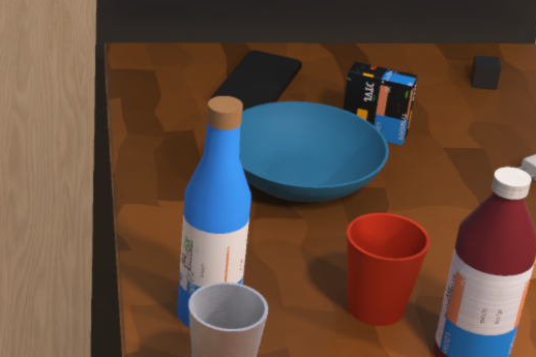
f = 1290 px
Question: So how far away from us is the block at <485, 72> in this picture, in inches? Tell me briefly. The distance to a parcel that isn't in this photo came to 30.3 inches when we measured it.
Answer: Close to 63.5 inches.

